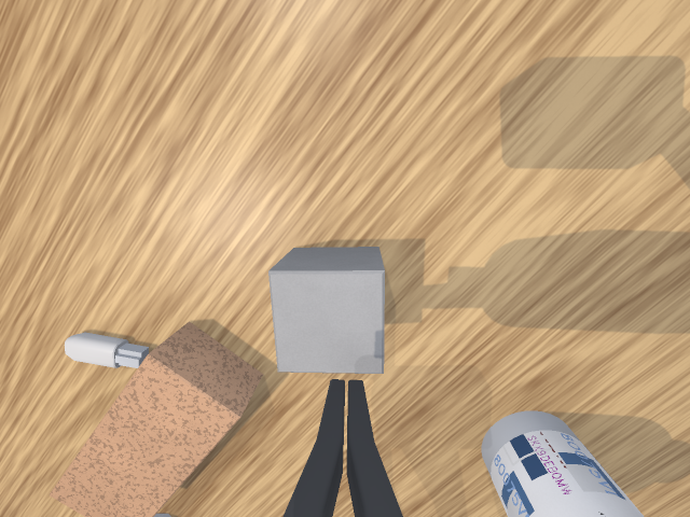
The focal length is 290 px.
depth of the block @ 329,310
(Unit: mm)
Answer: 123 mm.
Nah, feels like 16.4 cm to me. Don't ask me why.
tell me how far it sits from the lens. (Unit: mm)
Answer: 123 mm.
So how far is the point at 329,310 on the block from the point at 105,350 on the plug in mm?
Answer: 152 mm.
